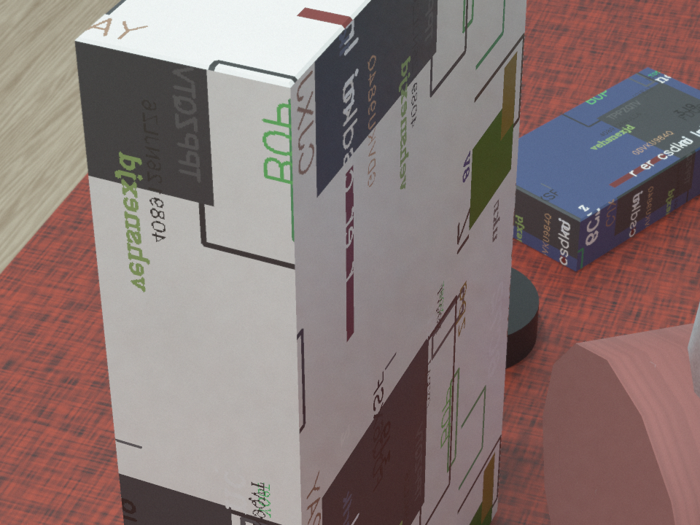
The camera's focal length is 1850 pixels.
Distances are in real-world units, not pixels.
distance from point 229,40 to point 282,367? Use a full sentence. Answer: Measured point to point, point 229,40 and point 282,367 are 91 millimetres apart.
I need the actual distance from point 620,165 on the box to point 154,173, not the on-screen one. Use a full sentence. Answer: The distance from point 620,165 on the box to point 154,173 is 468 millimetres.
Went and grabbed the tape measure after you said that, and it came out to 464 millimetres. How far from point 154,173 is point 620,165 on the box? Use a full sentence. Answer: The vector from point 620,165 on the box to point 154,173 has a length of 464 millimetres.
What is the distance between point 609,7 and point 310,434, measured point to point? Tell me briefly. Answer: Going straight from point 609,7 to point 310,434 covers 640 millimetres.
